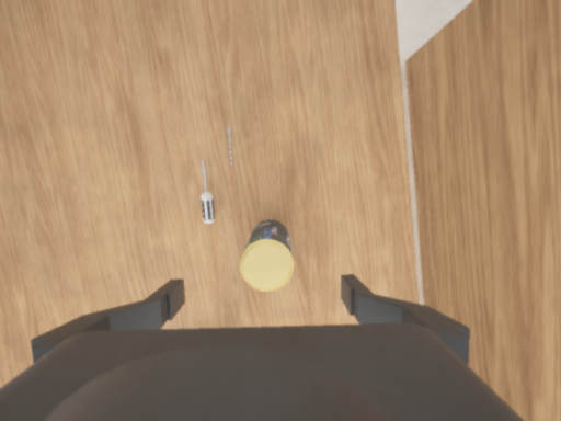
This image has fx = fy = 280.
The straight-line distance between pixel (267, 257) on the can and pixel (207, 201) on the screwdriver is 15.3 centimetres.
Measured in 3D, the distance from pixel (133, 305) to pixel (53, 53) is 42.7 centimetres.
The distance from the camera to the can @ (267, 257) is 26.9 centimetres.
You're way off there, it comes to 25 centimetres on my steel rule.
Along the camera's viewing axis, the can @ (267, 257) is 25 centimetres out.
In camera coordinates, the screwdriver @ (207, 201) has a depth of 35.3 centimetres.
